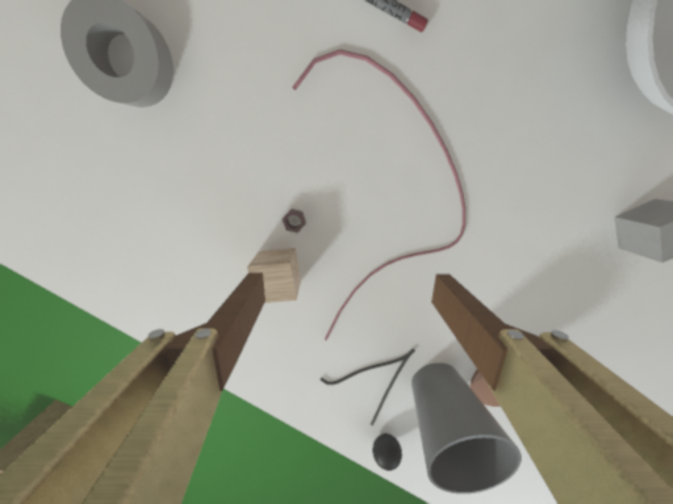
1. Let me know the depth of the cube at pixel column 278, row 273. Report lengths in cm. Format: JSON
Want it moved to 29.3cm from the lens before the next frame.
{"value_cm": 22.4}
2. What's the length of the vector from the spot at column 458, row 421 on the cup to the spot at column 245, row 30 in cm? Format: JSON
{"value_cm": 37.3}
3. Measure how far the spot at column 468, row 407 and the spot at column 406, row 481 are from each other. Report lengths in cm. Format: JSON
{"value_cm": 25.6}
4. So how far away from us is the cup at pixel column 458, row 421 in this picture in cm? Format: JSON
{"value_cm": 23.6}
